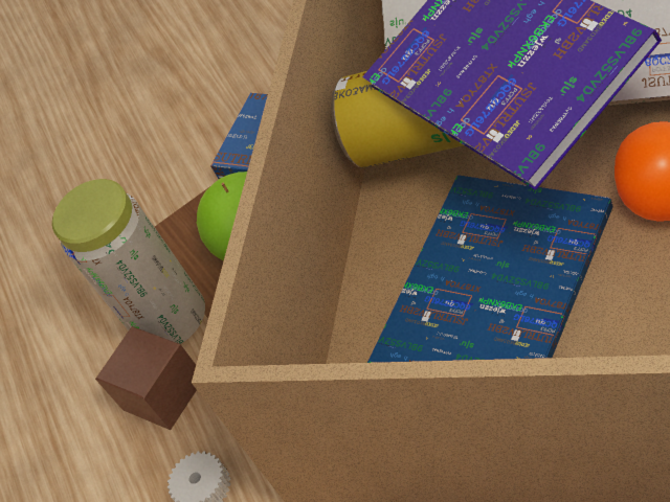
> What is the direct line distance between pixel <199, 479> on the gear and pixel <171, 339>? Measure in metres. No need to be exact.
Approximately 0.13 m.
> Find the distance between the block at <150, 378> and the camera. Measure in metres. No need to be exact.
Around 0.98 m.
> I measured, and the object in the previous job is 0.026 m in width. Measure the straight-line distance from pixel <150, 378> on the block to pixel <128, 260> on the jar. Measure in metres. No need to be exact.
My estimate is 0.09 m.
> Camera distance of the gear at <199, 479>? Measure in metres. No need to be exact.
Looks like 0.97 m.
